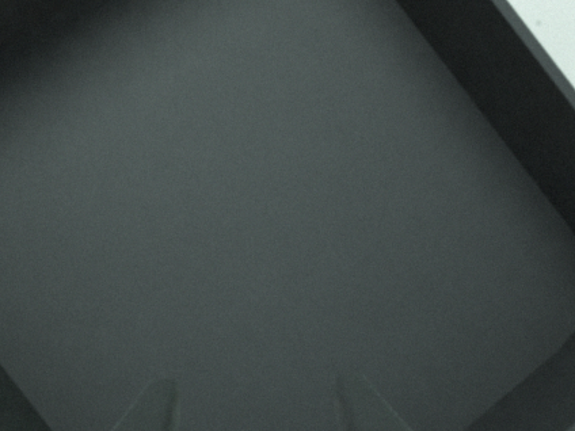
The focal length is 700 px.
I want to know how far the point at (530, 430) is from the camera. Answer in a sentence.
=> Its depth is about 30.1 centimeters.
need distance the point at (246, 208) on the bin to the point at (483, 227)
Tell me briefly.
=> 12 centimeters
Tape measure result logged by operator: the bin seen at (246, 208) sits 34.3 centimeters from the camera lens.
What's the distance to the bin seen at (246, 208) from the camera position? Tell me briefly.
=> 34.3 centimeters, going by the figure you gave.
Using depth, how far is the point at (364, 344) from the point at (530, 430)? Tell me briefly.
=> 8.4 centimeters
